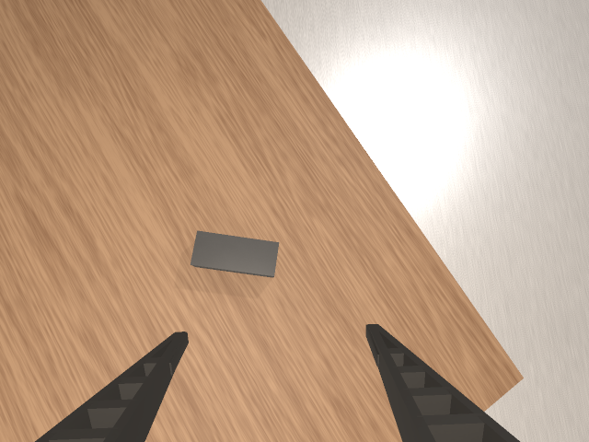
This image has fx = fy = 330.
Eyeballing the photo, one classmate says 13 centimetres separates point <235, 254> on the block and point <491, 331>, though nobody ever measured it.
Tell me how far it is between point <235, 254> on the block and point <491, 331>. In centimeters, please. About 23.5 centimetres.
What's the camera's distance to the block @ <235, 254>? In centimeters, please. About 26.6 centimetres.
